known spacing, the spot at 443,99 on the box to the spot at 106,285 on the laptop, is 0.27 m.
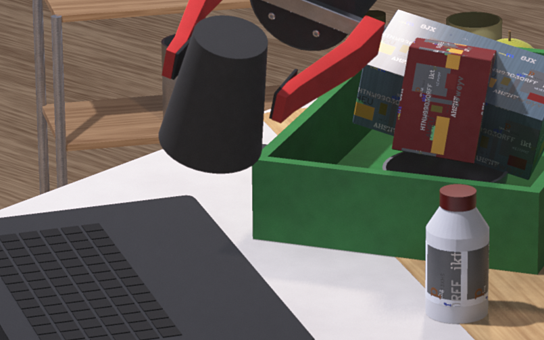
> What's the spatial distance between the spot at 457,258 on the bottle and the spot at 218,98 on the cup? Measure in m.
0.45 m.
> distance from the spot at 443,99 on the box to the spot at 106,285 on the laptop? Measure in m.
0.27 m.
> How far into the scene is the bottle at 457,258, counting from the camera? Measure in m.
1.96 m.
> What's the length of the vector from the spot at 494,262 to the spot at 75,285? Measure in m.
0.28 m.
